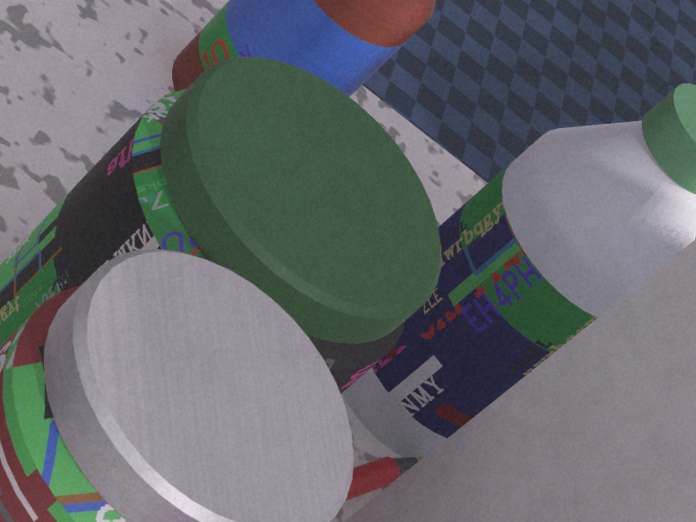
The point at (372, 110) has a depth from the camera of 81 centimetres.
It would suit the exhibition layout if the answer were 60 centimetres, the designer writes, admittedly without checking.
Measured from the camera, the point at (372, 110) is 81 centimetres away.
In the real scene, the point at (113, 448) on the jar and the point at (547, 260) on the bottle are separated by 23 centimetres, point to point.
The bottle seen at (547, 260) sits 66 centimetres from the camera.
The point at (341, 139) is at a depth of 60 centimetres.
